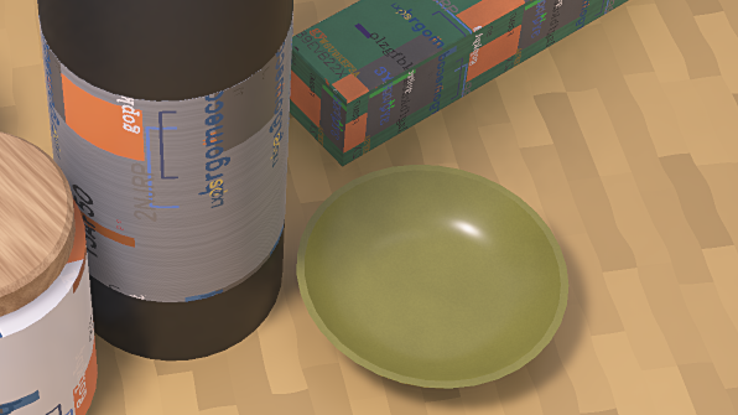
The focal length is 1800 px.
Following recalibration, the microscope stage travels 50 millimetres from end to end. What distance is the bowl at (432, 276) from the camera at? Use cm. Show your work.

Actual span: about 10.4 cm
Edge pixels: (297, 276), (567, 276)
Span in the image = 567 - 297 = 270 px
Distance = focal length * actual span / span in the image = 1800 * 10.4 / 270 = 69.3 cm
